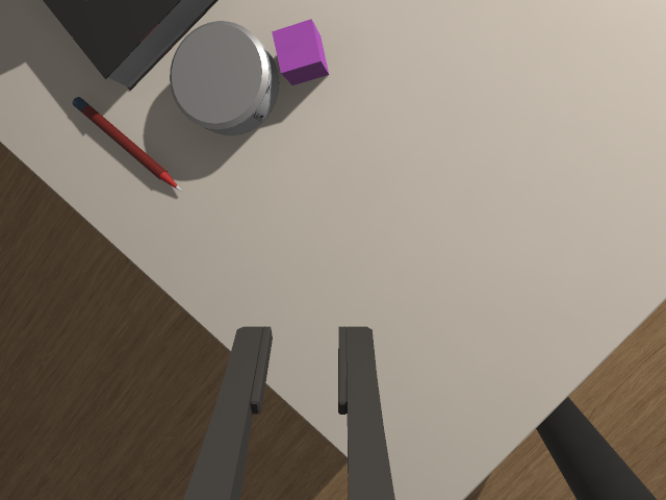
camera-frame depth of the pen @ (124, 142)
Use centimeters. Approximately 40.1cm
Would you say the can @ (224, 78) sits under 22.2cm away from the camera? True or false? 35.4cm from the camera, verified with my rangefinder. False
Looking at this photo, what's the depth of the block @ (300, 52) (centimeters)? Approximately 34.4cm
